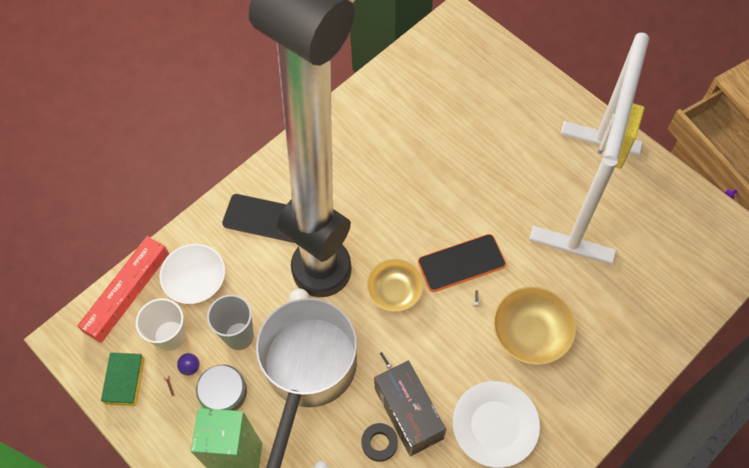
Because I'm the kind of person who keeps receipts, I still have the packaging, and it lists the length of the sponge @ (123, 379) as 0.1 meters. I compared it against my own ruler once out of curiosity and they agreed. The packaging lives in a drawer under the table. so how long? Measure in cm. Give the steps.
True size = 10.0 cm (as stated)
Answer: 10.0 cm
